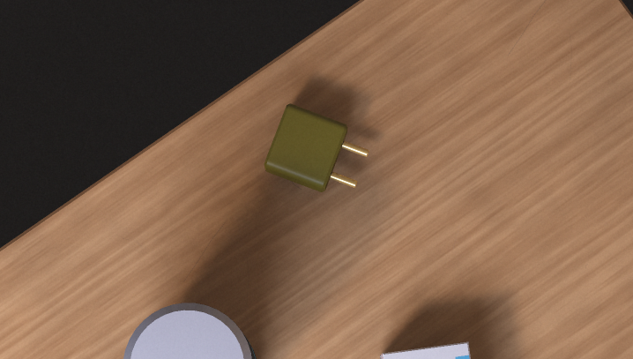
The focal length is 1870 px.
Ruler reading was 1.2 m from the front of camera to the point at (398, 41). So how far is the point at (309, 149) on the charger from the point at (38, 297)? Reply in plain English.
I get 0.195 m.
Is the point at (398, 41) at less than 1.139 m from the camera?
no
